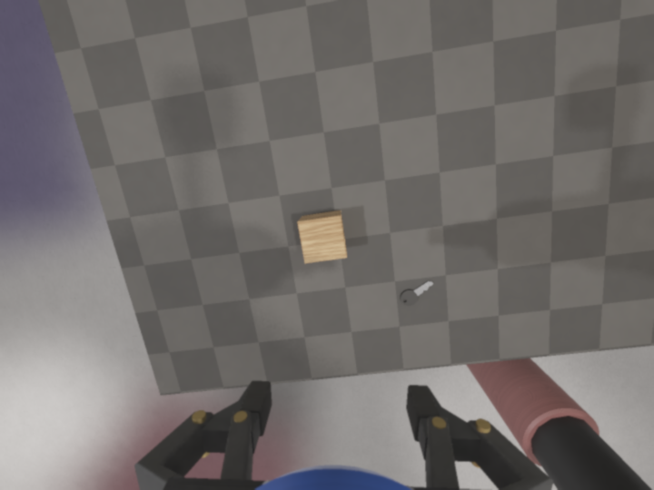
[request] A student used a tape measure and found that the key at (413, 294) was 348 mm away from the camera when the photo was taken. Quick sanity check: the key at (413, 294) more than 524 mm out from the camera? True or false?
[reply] False.
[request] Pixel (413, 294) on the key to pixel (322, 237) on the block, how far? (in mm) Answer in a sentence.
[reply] Taking depth into account, pixel (413, 294) on the key and pixel (322, 237) on the block are 132 mm apart.
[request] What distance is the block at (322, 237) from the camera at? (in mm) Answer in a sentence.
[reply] The block at (322, 237) is at a depth of 297 mm.
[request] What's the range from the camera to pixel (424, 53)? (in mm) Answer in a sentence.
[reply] The depth of pixel (424, 53) is 295 mm.
